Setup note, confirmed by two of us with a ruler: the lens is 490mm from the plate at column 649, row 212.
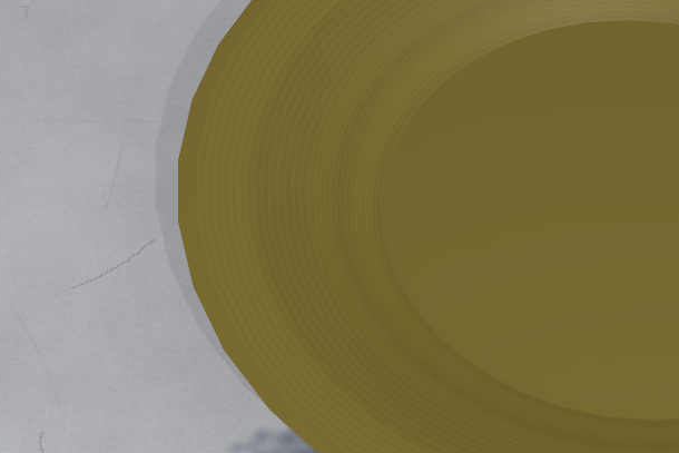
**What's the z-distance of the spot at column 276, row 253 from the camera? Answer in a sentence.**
The camera is 474mm from the spot at column 276, row 253.

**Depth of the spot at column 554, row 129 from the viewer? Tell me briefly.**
507mm.

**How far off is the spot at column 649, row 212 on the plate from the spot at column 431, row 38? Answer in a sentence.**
I get 72mm.

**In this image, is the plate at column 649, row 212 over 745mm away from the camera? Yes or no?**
no

